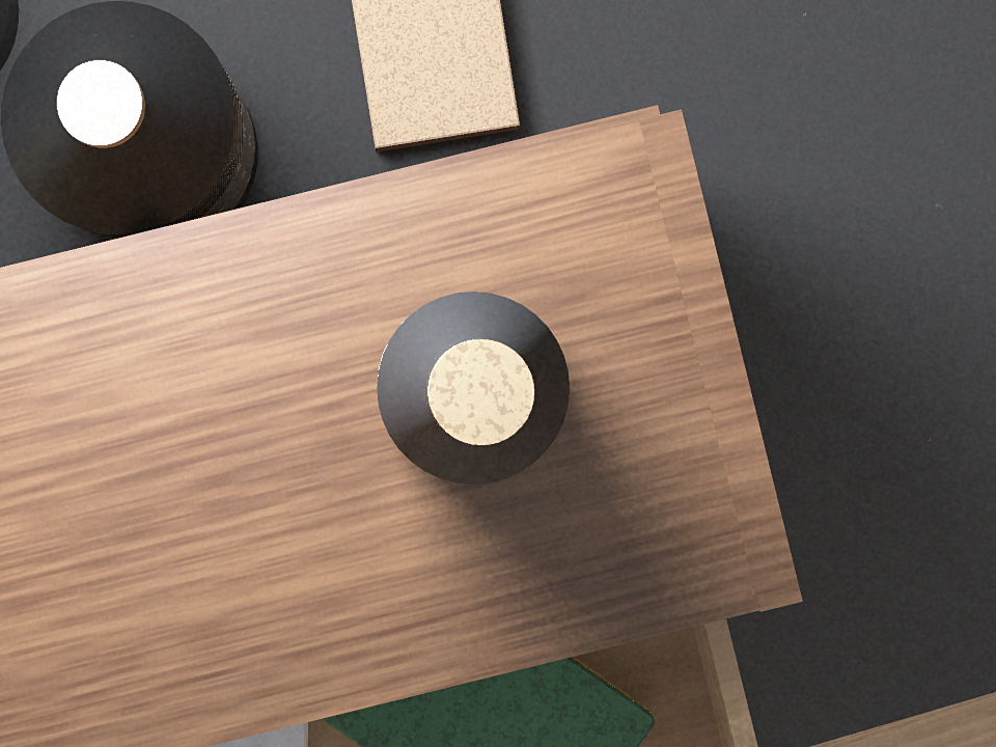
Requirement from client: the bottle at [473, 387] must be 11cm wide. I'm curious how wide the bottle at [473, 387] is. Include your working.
Distance: about 104.6 cm
Opposite edges: (405, 319), (541, 455)
Size in the image = sqrt((541 - 405)^2 + (455 - 319)^2) = 192 px
Focal length: about 3390 px
Real size = distance * size in the image / focal length = 104.6 * 192 / 3390 = 5.9 cm
